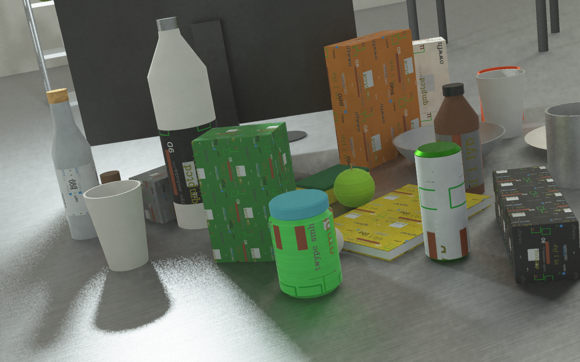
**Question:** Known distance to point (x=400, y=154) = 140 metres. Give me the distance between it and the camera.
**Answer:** It looks closer to 1.335 metres, so I'd double-check that 140 metres.

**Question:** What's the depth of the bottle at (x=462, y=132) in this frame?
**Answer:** 1.038 metres

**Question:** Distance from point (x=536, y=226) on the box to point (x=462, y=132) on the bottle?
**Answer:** 0.296 metres

